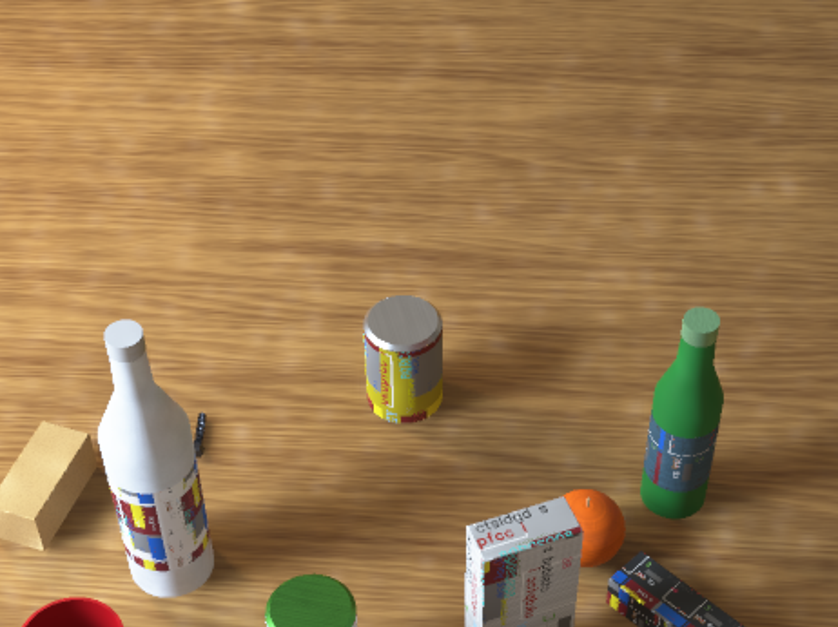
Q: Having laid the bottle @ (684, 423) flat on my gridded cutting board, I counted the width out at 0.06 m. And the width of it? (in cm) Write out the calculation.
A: Physical size = 6.0 cm (your figure)
Answer: 6.0 cm
